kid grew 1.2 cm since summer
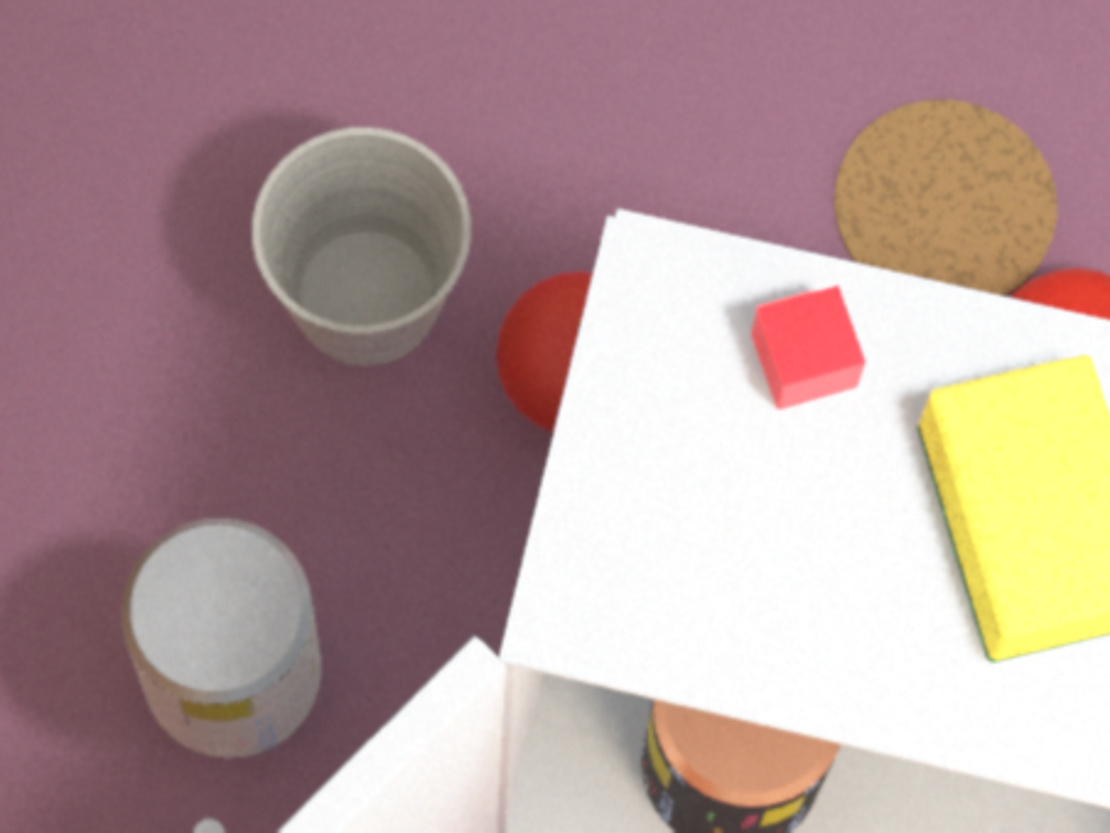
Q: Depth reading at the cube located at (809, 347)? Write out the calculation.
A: Actual span ≈ 3.3 cm
Edge pixels: (763, 362), (856, 331)
Apparent span = √((856 - 763)² + (362 - 331)²) = 98 px
Focal length ≈ 3640 px
Distance from the camera = focal length · actual span / apparent span = 3640 · 3.3 / 98 = 122.6 cm
